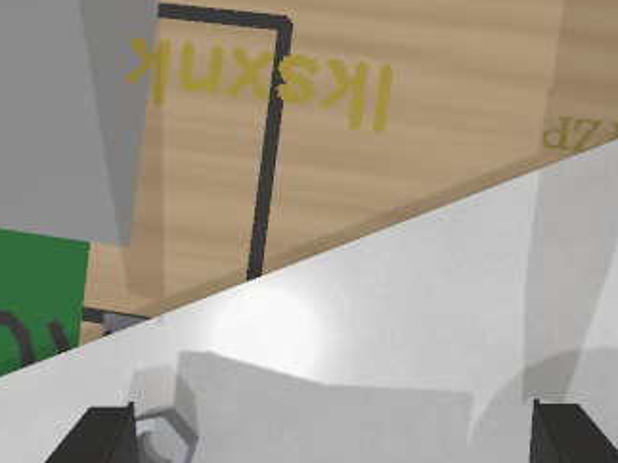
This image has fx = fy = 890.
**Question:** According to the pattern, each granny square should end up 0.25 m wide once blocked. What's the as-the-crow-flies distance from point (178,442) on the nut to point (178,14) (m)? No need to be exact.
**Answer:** approximately 0.08 m

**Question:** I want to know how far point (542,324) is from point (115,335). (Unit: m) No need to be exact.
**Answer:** approximately 0.08 m

